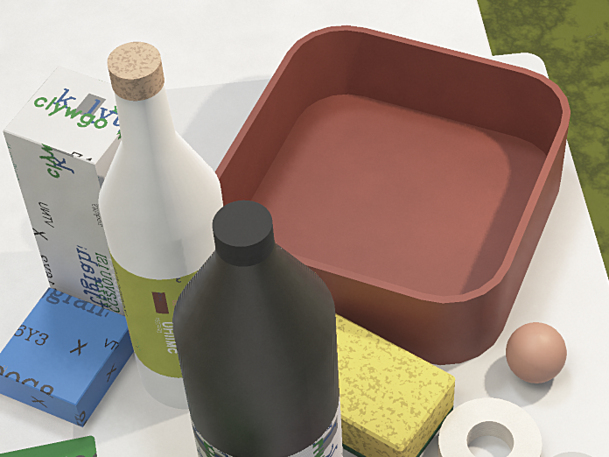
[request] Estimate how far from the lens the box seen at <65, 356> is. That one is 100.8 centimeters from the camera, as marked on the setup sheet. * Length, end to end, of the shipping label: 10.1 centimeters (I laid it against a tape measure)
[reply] 100.8 centimeters.
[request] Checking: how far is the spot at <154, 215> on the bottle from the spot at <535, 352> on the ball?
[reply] 29.2 centimeters.
